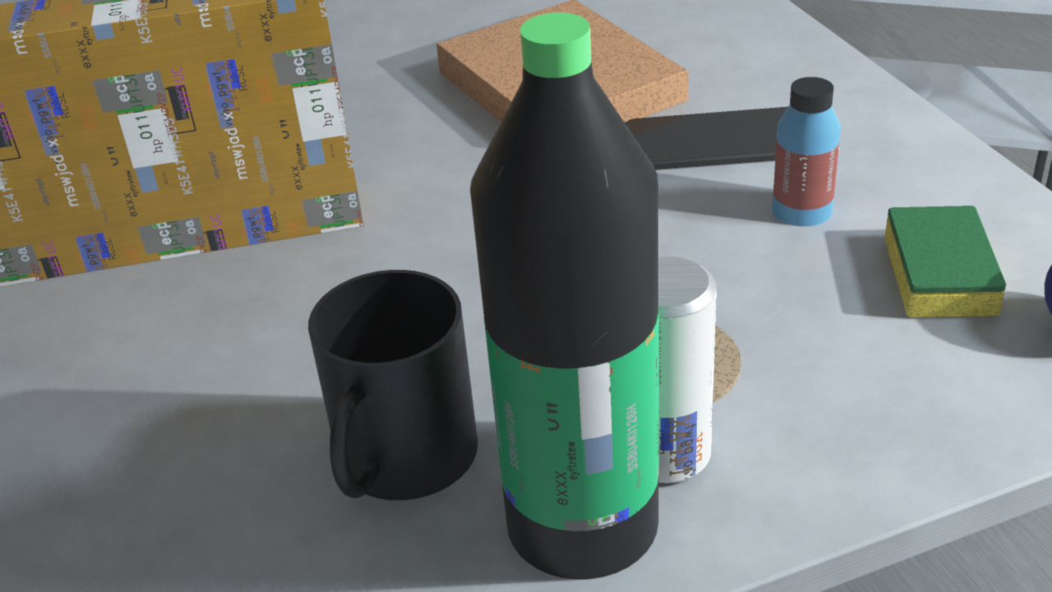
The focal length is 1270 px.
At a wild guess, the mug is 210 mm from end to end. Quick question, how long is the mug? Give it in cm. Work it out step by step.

Distance from the camera ≈ 75.8 cm
Edges: (378, 270), (407, 499)
Apparent size = sqrt((407 - 378)^2 + (499 - 270)^2) = 231 px
Real size = distance from the camera * apparent size / focal length = 75.8 * 231 / 1270 = 13.8 cm
